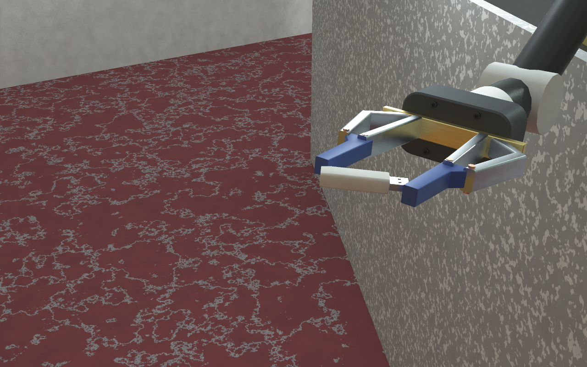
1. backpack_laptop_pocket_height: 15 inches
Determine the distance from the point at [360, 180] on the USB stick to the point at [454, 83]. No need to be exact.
I get 29 inches.
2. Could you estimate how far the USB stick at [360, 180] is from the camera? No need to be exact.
Maybe 17 inches.
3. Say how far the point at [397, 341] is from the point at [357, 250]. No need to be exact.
They're about 17 inches apart.
